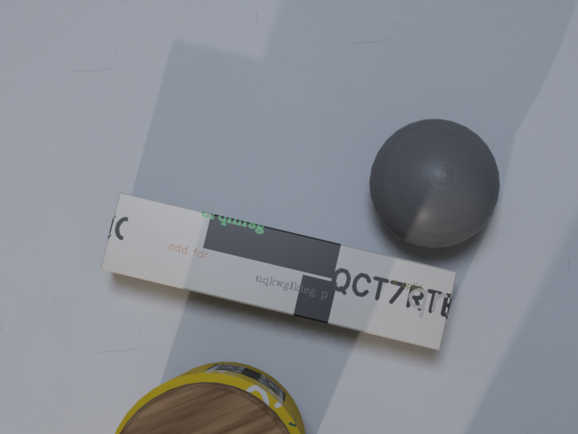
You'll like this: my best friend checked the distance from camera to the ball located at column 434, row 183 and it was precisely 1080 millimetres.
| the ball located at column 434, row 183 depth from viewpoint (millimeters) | 1080 |
